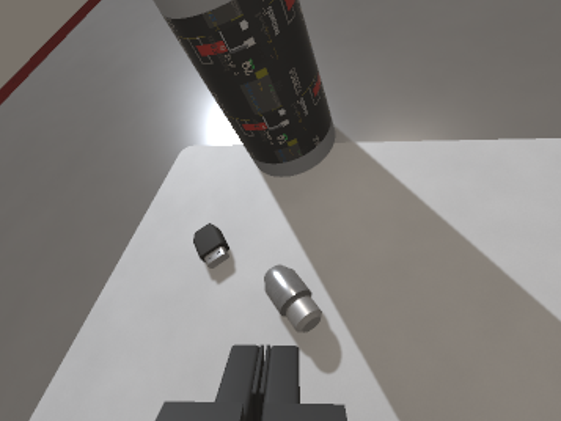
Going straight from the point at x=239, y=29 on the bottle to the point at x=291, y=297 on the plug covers 0.129 metres.
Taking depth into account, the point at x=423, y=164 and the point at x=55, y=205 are 0.335 metres apart.
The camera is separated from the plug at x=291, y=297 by 0.158 metres.
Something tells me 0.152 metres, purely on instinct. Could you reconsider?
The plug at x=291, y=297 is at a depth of 0.158 metres.
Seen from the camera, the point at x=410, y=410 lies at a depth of 0.131 metres.
